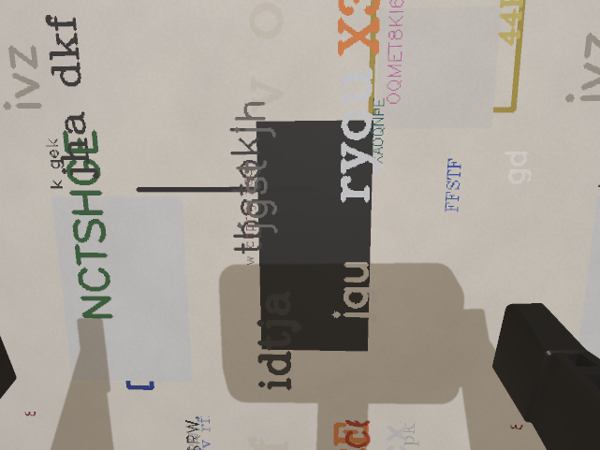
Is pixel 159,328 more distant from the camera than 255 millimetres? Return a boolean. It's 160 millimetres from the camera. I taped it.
False
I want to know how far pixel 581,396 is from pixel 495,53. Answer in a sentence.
Measured in 3D, the distance from pixel 581,396 to pixel 495,53 is 107 millimetres.
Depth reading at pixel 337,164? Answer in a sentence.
The distance from the camera to pixel 337,164 is 146 millimetres.
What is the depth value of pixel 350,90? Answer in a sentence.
Along the camera's viewing axis, pixel 350,90 is 142 millimetres out.
